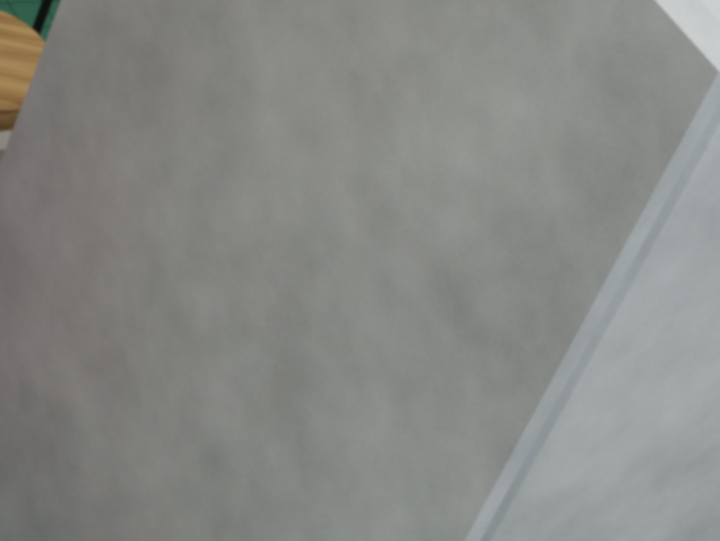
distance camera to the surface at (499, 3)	990 mm.
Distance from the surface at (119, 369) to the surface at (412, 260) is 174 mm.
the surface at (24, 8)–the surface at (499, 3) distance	572 mm.
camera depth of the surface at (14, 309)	1224 mm.
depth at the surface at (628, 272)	976 mm.
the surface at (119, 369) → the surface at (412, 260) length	174 mm.
